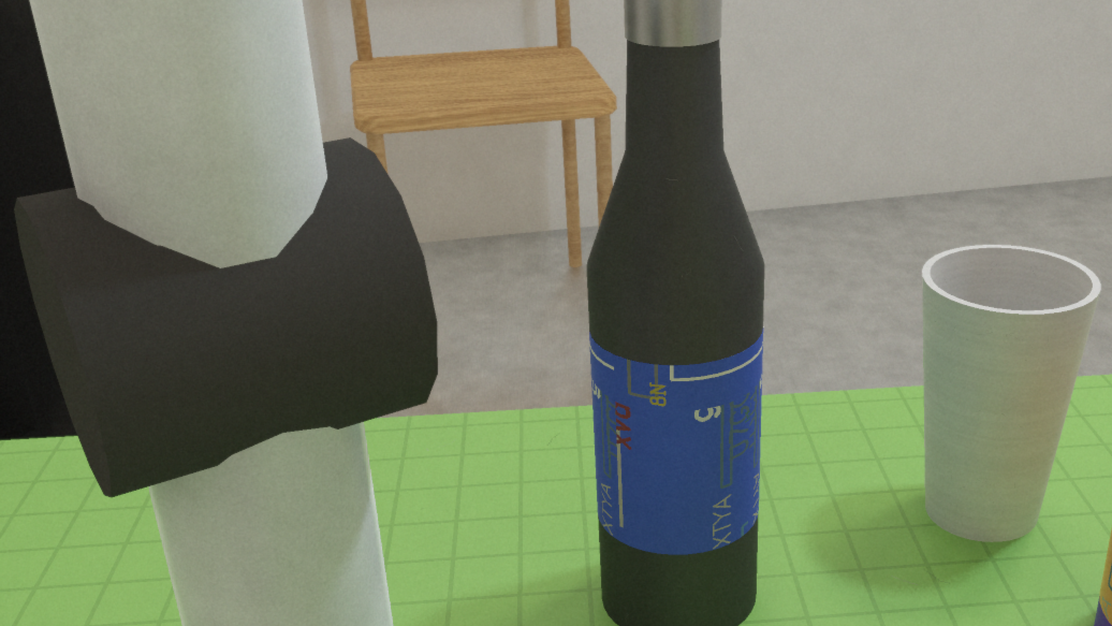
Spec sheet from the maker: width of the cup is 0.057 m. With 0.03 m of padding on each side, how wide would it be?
0.117 m.
